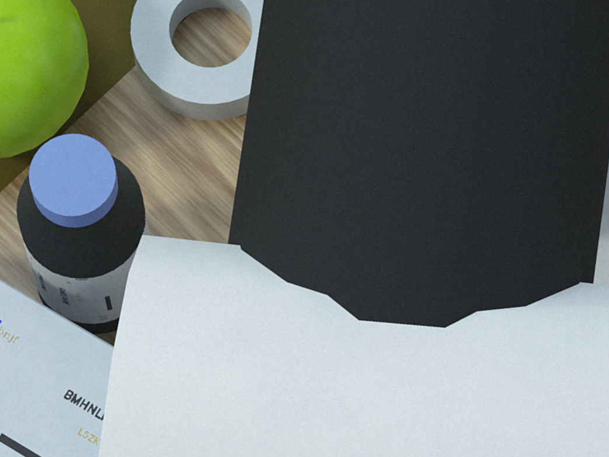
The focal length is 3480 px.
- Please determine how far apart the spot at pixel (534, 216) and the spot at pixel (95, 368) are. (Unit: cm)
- 51.6 centimetres
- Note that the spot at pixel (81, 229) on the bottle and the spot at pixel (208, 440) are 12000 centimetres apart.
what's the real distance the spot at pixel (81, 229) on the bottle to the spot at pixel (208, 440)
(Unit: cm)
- 12000 centimetres can't be right. It looks like about 51 centimetres.
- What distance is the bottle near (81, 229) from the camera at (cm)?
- 121.4 centimetres
